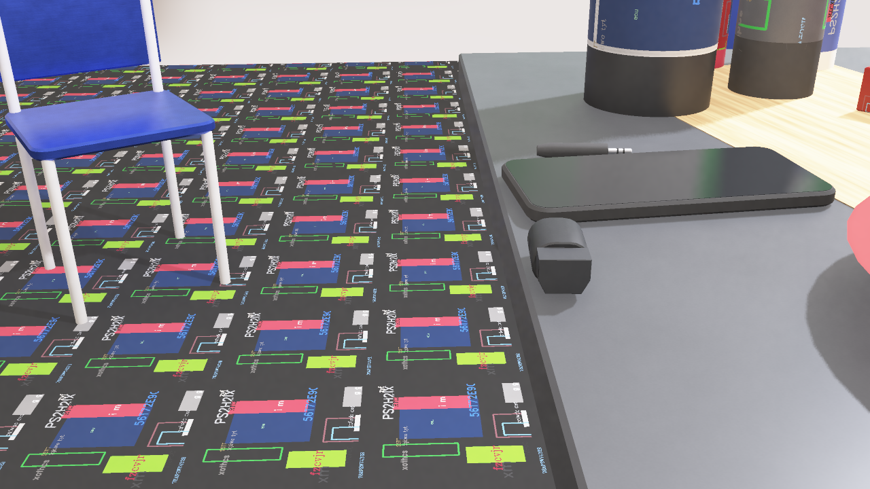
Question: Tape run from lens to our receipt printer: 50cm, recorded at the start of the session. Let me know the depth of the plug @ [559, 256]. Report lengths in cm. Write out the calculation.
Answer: Physical size ≈ 2.4 cm
Edge pixels: (530, 256), (590, 256)
Size in pixels = 590 − 530 = 60 px
Focal length ≈ 830 px
Depth = focal length × physical size ÷ size in pixels = 830 × 2.4 ÷ 60 = 33.2 cm
